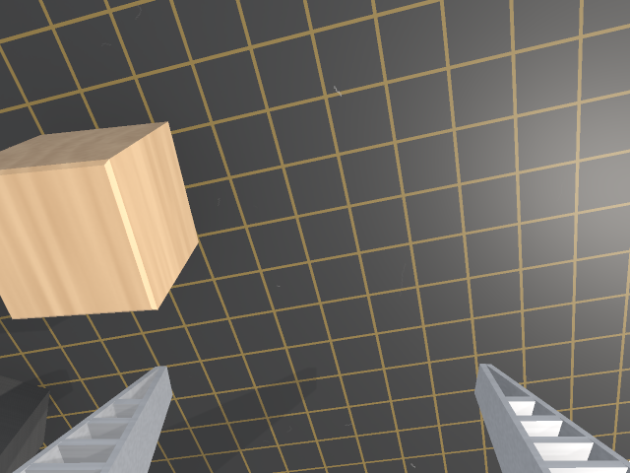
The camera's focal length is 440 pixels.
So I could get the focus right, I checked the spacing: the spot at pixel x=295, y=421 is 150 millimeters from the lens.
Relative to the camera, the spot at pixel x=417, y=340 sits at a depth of 133 millimeters.
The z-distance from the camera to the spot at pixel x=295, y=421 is 150 millimeters.
